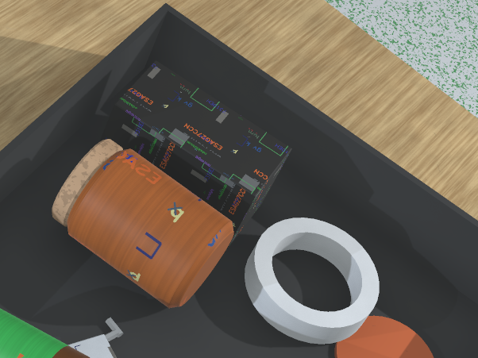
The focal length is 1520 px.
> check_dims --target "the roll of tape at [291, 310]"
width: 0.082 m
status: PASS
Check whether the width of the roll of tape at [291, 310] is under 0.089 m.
yep

